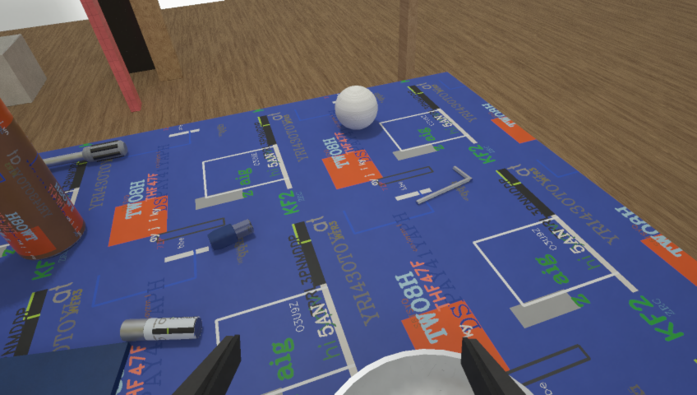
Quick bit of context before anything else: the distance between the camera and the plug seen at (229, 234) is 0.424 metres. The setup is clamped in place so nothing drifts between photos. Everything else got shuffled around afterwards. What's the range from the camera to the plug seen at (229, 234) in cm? 42.4
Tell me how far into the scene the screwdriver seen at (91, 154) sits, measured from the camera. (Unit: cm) 55.9
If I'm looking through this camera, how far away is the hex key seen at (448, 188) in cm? 48.1
